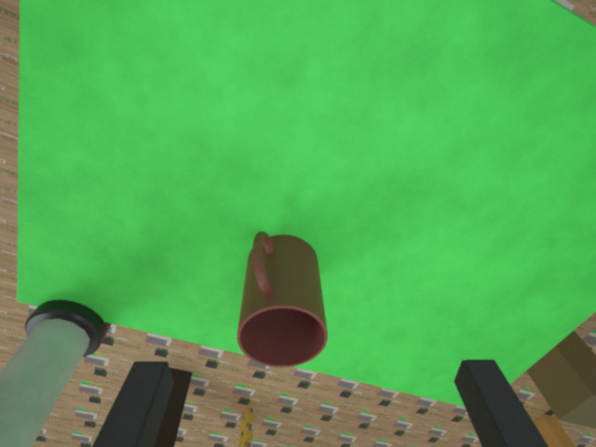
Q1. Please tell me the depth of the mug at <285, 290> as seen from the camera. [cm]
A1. Close to 31.9 cm.

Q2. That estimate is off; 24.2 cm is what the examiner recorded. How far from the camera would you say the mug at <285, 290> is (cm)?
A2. 24.2 cm, going by the figure you gave.

